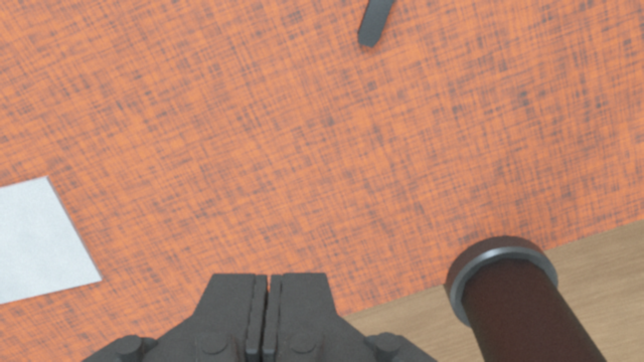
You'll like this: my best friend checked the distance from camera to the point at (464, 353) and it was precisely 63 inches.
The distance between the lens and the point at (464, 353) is 63 inches.
